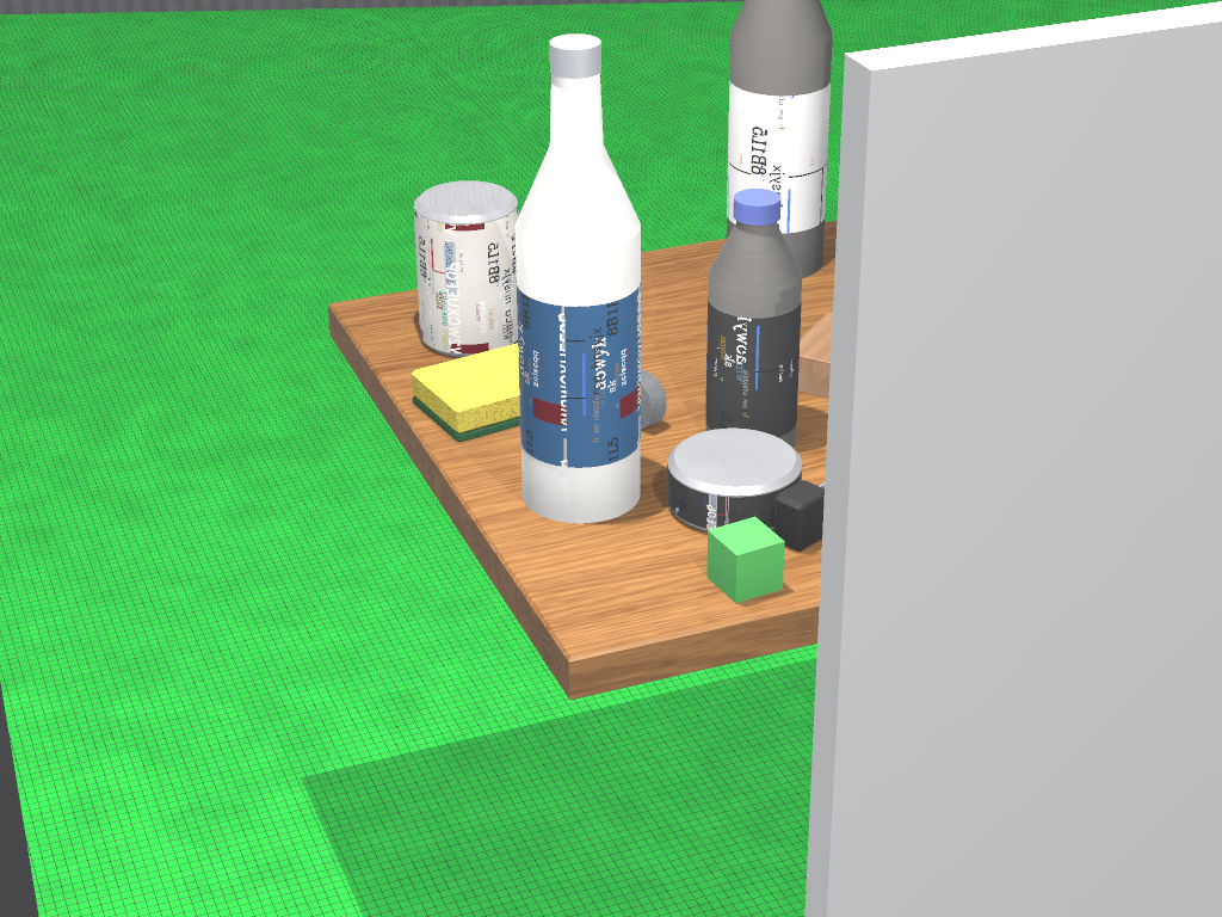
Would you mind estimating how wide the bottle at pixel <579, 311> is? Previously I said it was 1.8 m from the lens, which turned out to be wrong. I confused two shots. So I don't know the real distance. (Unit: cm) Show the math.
Distance from the camera ≈ 135.5 cm
Opposite edges: (517, 278), (640, 278)
Size in pixels = 640 − 517 = 123 px
Focal length ≈ 2250 px
Actual size = distance from the camera × size in pixels / focal length = 135.5 × 123 / 2250 = 7.4 cm
